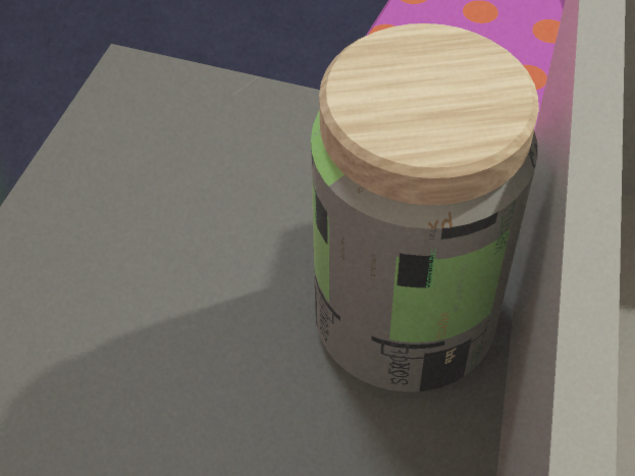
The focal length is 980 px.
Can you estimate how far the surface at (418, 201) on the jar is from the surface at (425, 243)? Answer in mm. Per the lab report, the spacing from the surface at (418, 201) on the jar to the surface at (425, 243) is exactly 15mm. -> 15
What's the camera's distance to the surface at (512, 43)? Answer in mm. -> 455
